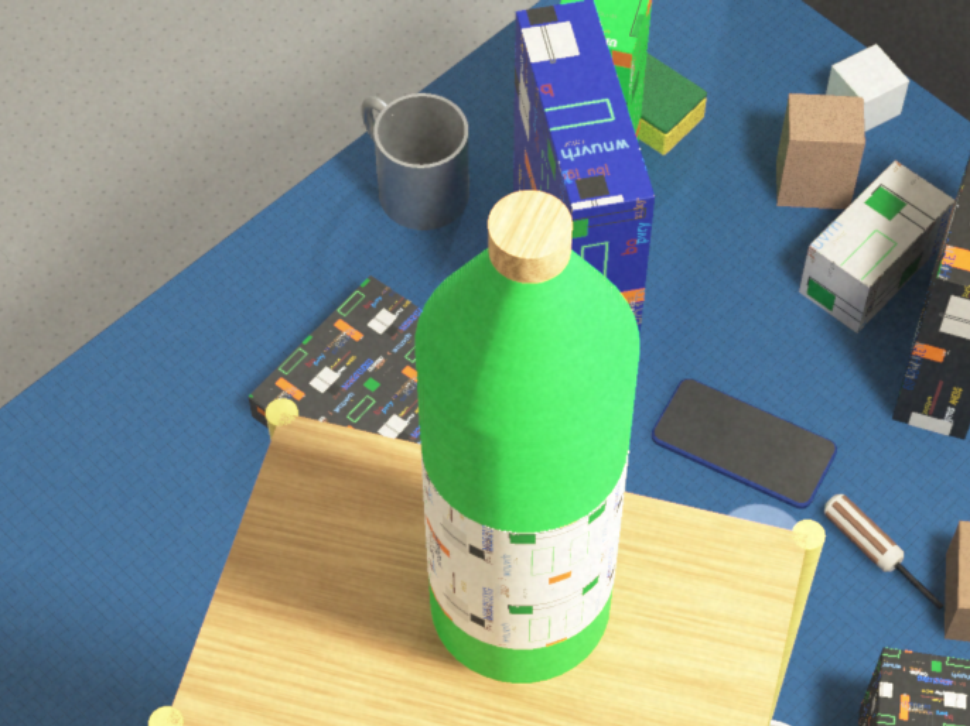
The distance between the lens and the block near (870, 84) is 1.85 meters.
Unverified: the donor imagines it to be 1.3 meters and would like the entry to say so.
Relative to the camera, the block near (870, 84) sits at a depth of 1.85 meters.
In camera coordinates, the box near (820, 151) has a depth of 1.77 meters.
